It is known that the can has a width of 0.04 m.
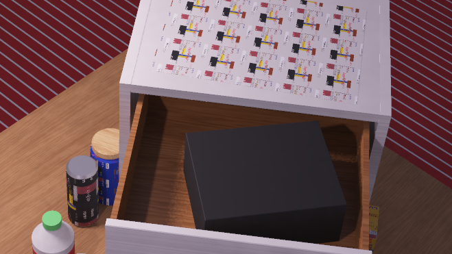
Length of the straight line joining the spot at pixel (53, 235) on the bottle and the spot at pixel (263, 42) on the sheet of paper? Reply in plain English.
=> In the real scene, the spot at pixel (53, 235) on the bottle and the spot at pixel (263, 42) on the sheet of paper are separated by 0.36 m, point to point.
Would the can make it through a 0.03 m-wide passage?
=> No
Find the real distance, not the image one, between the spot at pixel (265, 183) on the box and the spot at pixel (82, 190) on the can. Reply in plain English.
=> The 3D distance between the spot at pixel (265, 183) on the box and the spot at pixel (82, 190) on the can comes to 0.37 m.
